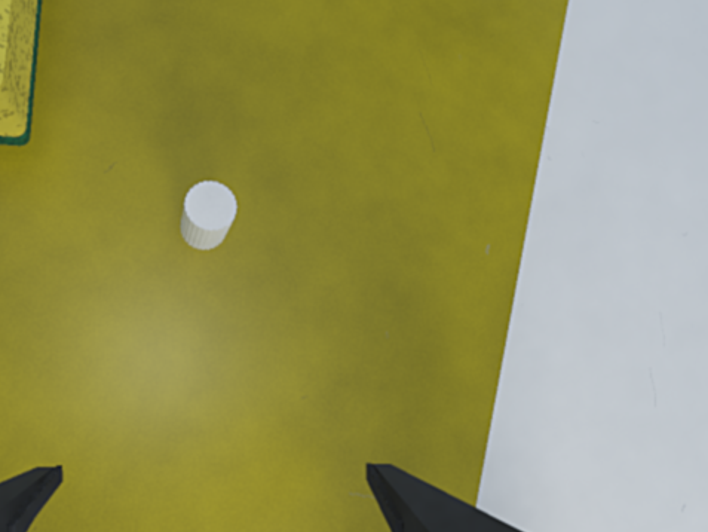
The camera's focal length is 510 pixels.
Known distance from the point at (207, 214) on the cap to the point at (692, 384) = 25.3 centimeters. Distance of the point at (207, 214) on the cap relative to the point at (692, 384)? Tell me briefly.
That's given as 25.3 centimeters.
